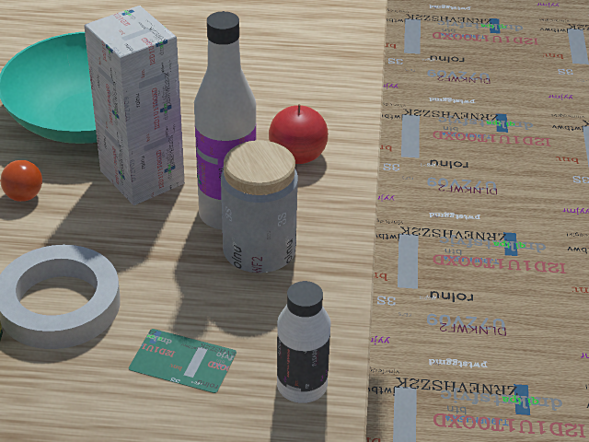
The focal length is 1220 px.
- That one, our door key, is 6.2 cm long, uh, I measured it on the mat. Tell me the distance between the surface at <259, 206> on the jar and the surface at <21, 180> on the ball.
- 27 cm.
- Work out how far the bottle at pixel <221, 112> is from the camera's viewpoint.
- 114.7 cm.
